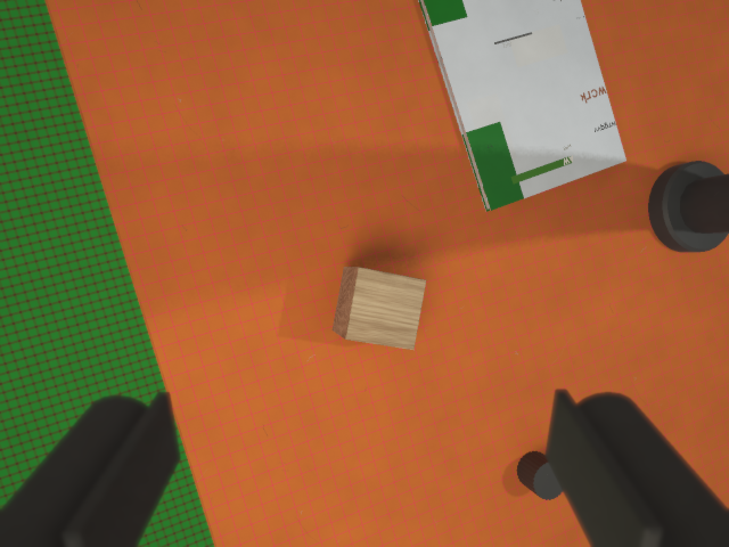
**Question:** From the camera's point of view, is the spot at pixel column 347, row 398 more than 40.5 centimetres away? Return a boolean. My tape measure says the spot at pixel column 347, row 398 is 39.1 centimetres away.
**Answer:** false

